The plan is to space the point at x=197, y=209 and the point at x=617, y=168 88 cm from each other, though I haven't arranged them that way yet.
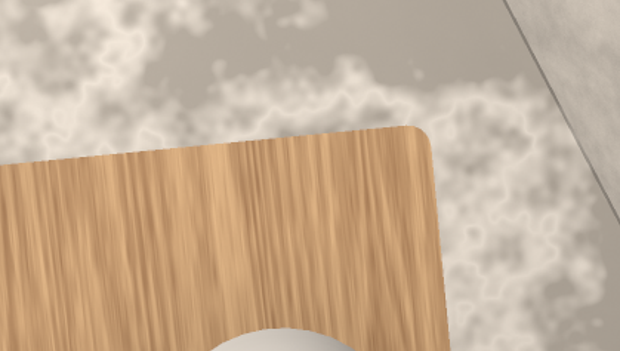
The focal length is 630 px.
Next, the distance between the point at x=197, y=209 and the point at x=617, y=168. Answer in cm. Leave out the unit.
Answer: 66.6
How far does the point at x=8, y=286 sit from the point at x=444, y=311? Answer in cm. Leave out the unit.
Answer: 15.1
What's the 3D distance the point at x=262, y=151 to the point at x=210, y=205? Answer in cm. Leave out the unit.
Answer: 2.6
